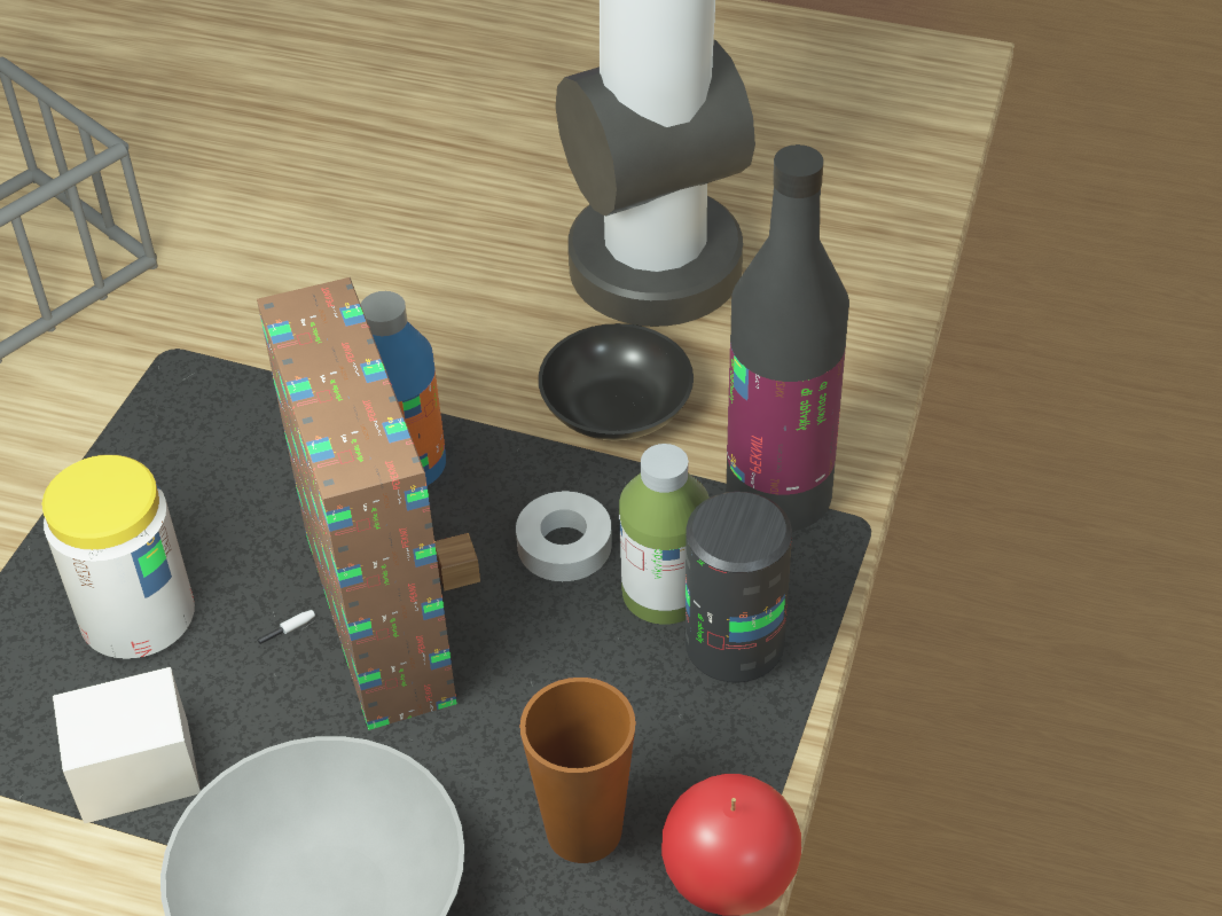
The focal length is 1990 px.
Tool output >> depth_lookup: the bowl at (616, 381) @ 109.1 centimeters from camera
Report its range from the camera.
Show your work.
Distance = 109.1 cm (given)
Answer: 109.1 cm
